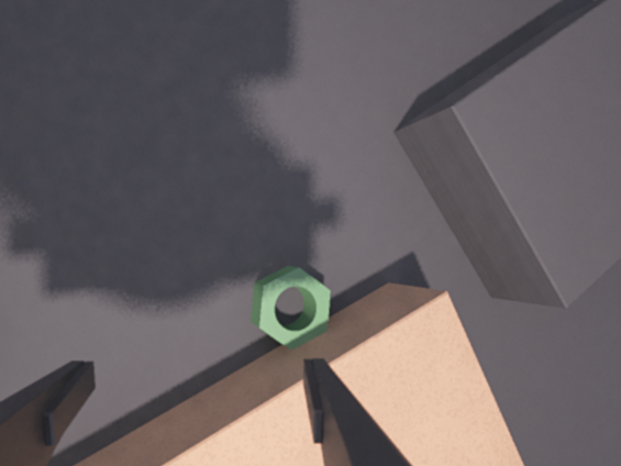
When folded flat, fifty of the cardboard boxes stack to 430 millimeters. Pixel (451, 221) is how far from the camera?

About 255 millimeters.

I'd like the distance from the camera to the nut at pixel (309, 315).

About 217 millimeters.

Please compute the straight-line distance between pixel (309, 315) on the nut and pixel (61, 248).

About 115 millimeters.

